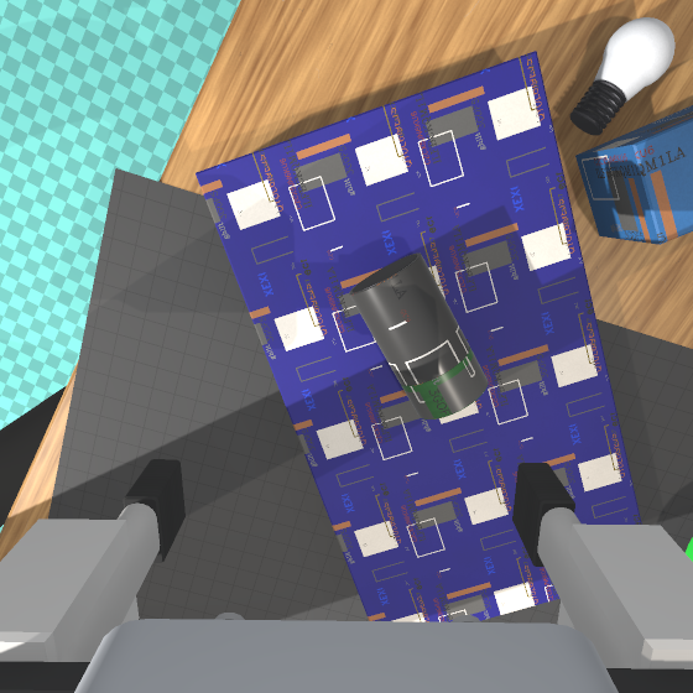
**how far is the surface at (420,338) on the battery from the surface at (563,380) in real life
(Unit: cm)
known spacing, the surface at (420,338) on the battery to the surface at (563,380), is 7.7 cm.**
7.7 cm

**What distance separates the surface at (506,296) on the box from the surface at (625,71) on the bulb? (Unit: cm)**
approx. 9.7 cm

